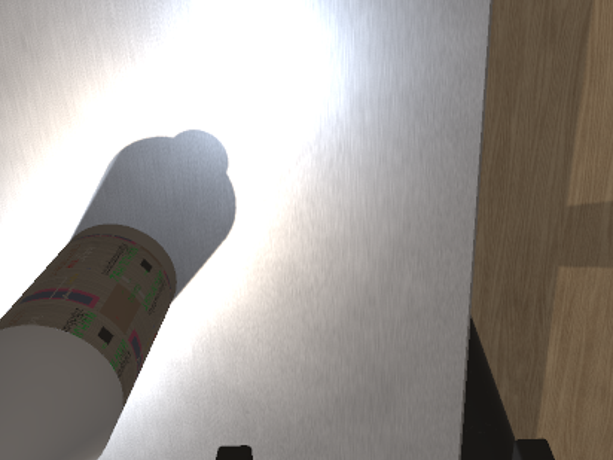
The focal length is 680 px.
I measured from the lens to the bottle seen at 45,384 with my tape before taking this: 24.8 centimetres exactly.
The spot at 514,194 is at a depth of 119.2 centimetres.
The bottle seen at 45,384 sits 24.8 centimetres from the camera.
